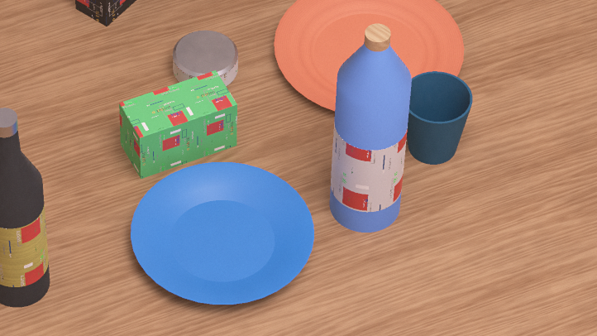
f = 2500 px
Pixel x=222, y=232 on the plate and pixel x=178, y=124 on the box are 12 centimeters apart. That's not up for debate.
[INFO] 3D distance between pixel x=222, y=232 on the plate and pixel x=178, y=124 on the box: 12 centimeters
